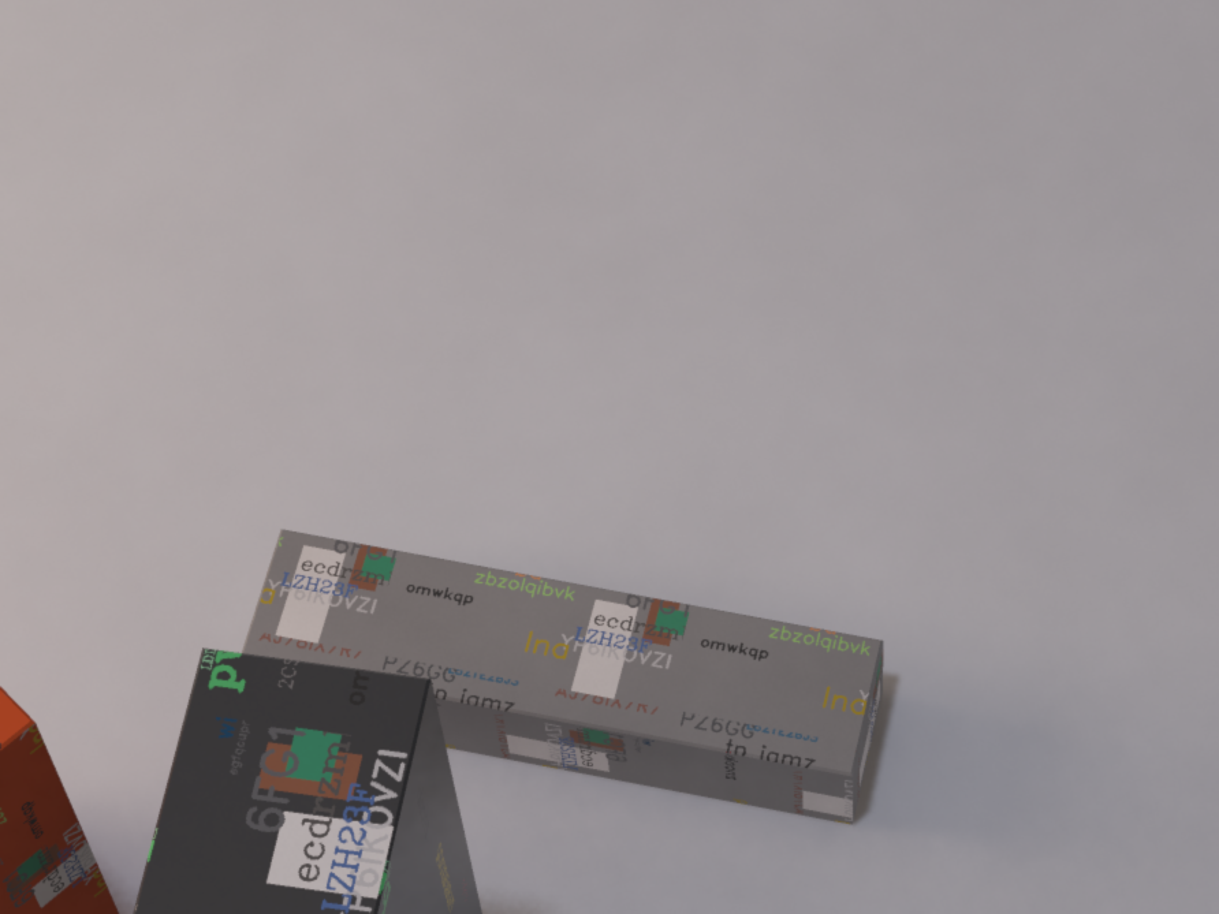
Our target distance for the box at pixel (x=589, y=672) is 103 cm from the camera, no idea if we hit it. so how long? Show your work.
Distance from the camera ≈ 109.4 cm
Opposite edges: (253, 616), (872, 733)
Size in the image = √((872 − 253)² + (733 − 616)²) = 630 px
Focal length ≈ 3750 px
True size = distance from the camera × size in the image ÷ focal length = 109.4 × 630 ÷ 3750 = 18.4 cm
